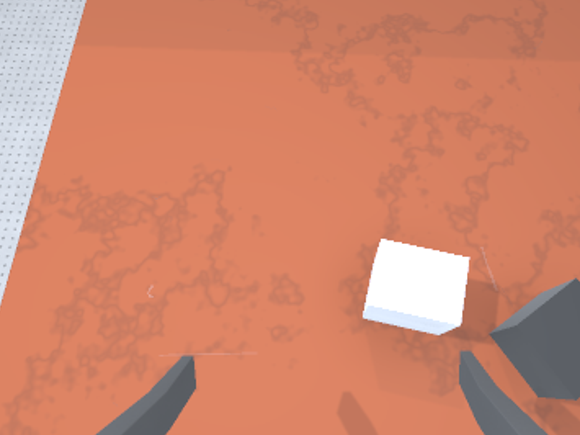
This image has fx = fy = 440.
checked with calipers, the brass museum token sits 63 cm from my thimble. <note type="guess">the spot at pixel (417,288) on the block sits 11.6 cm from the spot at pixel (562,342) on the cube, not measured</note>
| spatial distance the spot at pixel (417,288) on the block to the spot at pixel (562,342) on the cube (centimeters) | 8.2 |
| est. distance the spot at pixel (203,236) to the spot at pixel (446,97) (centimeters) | 20.4 |
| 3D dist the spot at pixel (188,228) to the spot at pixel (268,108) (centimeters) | 10.5 |
